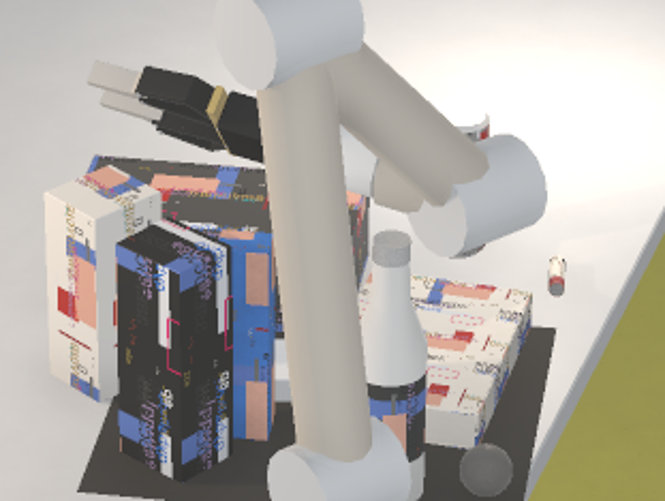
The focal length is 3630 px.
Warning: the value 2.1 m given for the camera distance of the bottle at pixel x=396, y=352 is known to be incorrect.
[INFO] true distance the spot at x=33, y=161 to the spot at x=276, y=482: 0.9 m
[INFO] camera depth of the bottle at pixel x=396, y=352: 2.9 m
